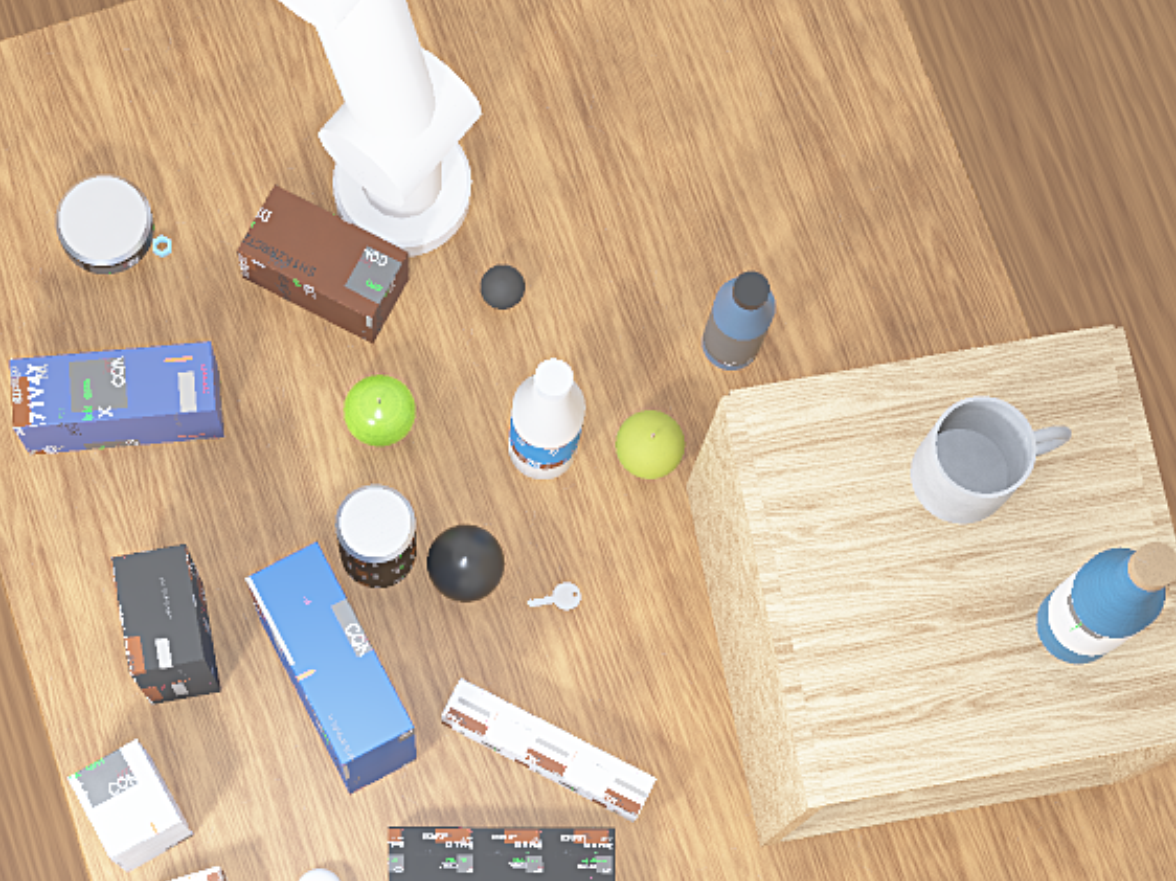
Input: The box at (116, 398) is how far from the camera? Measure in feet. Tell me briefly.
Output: Estimated at 7.5 ft.
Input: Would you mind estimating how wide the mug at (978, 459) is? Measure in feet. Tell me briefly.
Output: That'd be about 0.3 ft.
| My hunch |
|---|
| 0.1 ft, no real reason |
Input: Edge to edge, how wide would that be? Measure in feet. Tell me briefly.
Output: I'd estimate 0.3 ft.
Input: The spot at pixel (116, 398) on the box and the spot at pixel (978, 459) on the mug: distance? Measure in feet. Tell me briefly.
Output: ~2.4 ft
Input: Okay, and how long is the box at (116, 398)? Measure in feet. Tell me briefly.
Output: Somewhere around 0.6 ft.
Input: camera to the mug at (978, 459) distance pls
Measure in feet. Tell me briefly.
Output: That's 6.7 ft.
